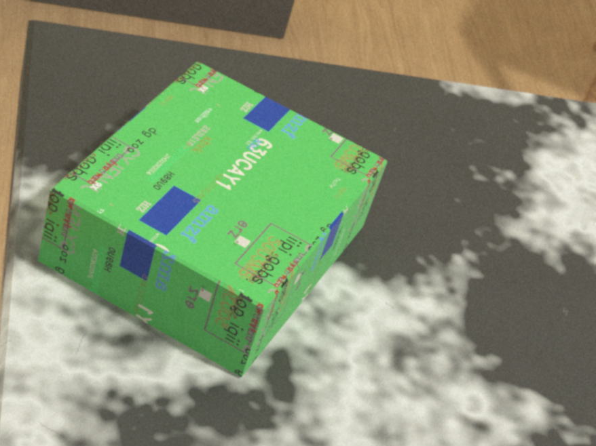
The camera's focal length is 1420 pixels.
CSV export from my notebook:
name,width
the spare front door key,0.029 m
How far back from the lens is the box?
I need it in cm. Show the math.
Physical size ≈ 7.6 cm
Edge pixels: (100, 146), (323, 274)
Size in pixels = sqrt((323 - 100)^2 + (274 - 146)^2) = 257 px
Distance from the camera = focal length * physical size / size in pixels = 1420 * 7.6 / 257 = 42.0 cm
